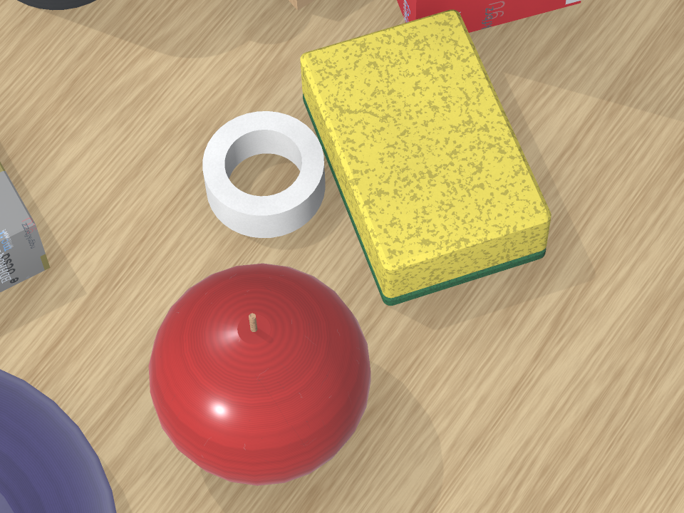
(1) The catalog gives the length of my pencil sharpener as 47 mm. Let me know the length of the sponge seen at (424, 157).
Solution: The true length of the sponge seen at (424, 157), not its pixel size, is 112 mm.
